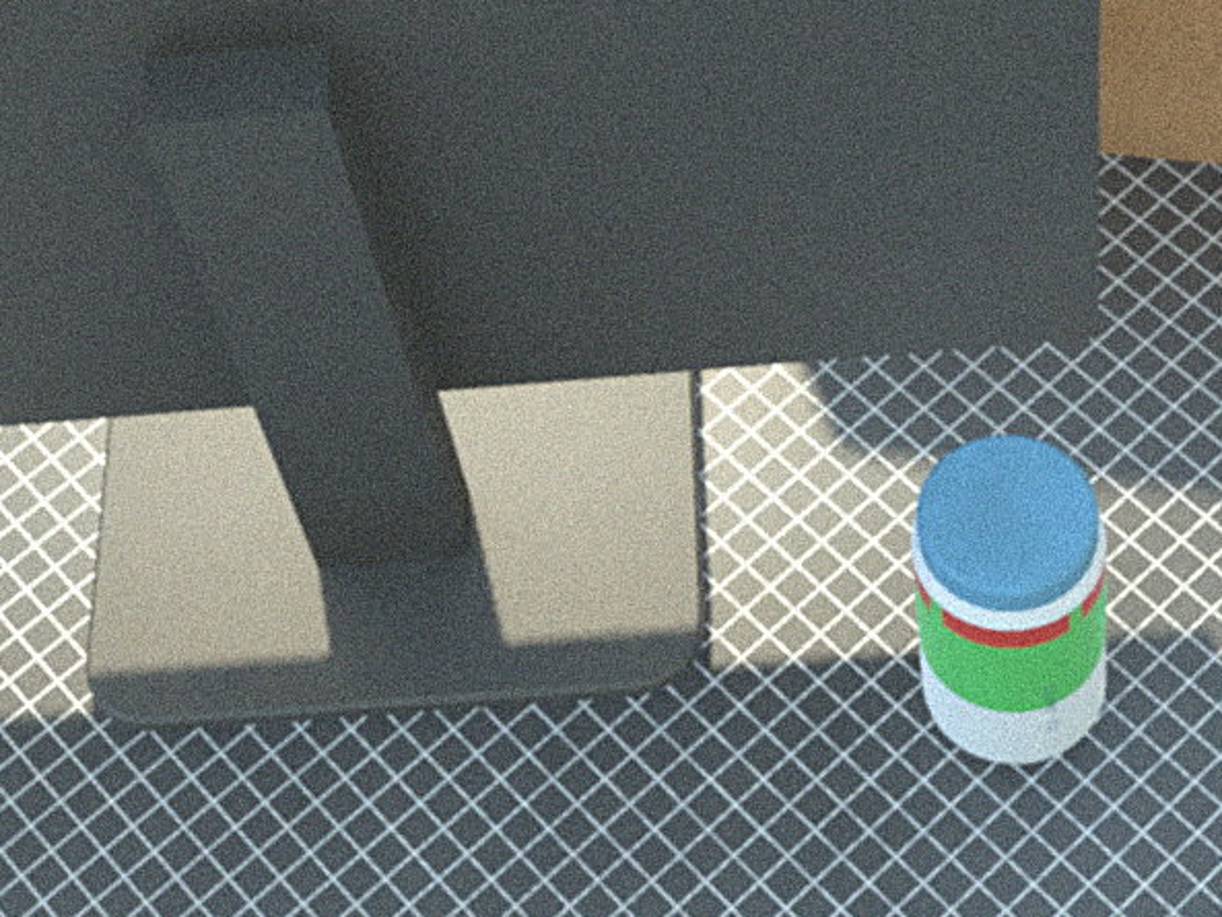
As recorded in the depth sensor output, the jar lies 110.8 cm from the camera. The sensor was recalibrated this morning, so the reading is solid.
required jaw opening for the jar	6.8 cm
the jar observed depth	110.8 cm
